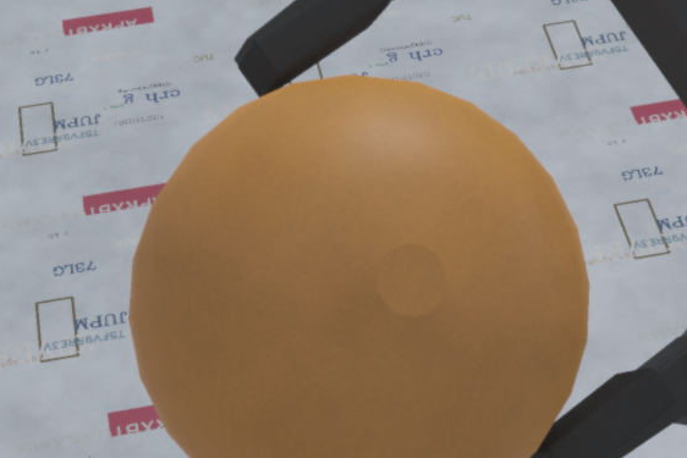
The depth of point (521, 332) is 30.1cm.
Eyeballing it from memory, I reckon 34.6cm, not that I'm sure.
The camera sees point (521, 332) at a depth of 30.1cm.
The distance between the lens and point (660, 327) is 148cm.
